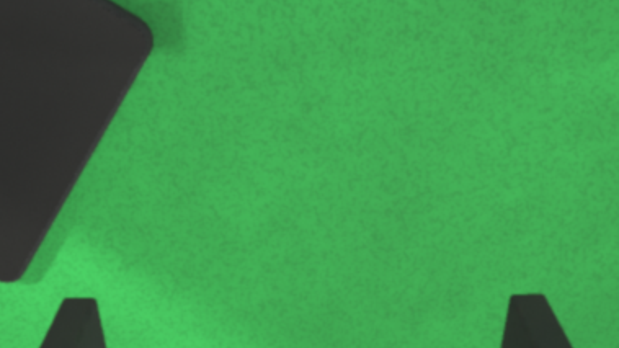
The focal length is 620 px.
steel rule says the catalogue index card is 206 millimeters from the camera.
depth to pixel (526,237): 285 millimeters
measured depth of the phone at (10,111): 239 millimeters
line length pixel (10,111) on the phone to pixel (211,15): 88 millimeters
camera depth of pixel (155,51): 238 millimeters
